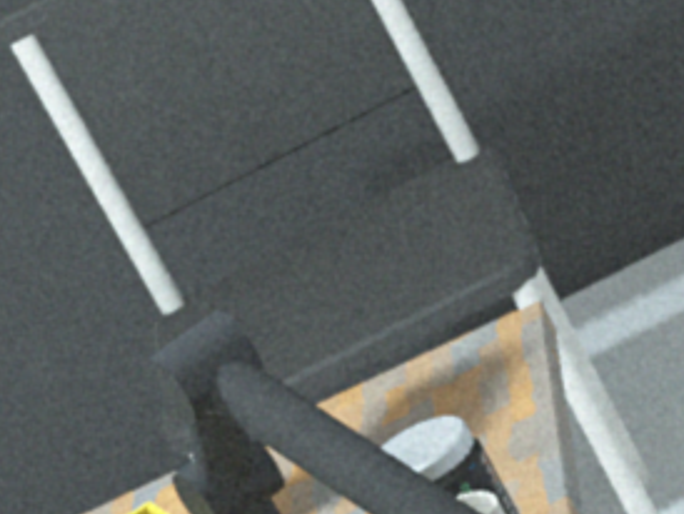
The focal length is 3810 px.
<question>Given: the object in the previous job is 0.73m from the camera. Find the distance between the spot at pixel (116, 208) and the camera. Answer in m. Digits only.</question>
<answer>4.31</answer>
